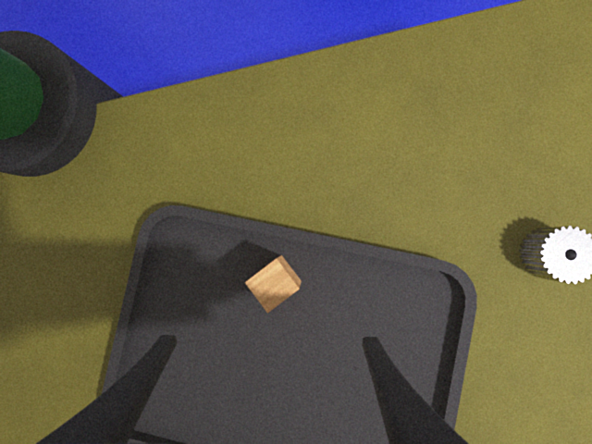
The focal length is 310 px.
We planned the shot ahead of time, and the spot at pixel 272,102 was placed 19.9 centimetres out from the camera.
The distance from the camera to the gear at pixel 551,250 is 16.8 centimetres.
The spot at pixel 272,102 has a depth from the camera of 19.9 centimetres.
